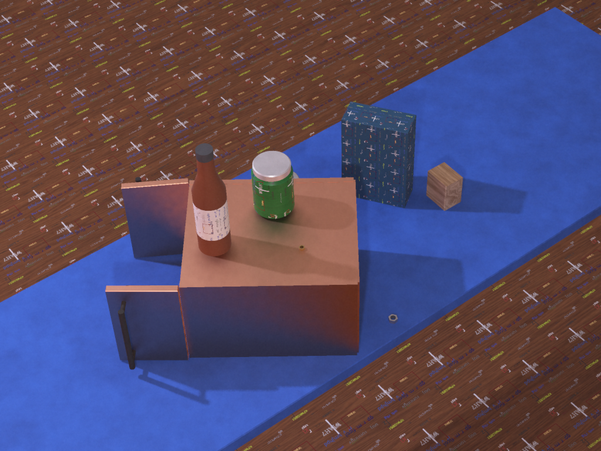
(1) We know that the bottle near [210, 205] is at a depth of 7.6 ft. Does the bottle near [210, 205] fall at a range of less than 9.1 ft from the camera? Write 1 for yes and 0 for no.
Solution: 1
